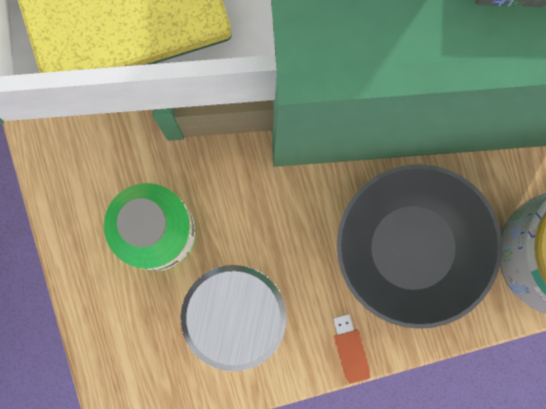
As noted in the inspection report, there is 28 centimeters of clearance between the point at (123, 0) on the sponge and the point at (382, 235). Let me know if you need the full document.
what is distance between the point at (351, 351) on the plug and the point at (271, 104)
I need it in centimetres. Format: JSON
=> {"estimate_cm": 20.2}
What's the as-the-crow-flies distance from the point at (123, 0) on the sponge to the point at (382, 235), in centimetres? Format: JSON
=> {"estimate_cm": 28}
